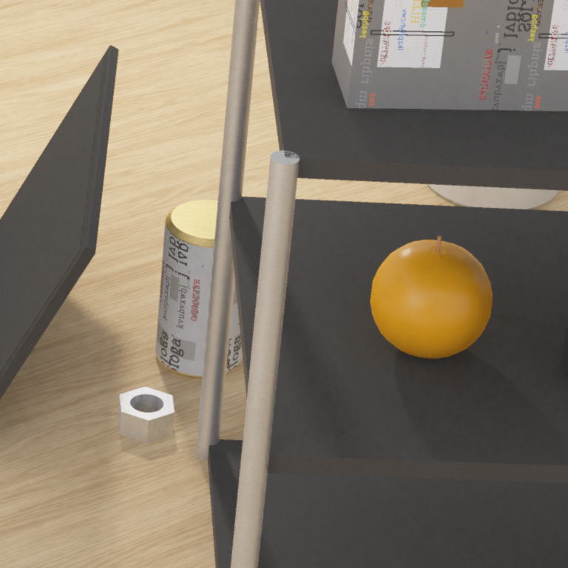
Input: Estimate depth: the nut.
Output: 2.1 m
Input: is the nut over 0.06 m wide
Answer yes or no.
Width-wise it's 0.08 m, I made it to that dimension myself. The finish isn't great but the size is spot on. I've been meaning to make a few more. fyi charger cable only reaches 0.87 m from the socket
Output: Yes
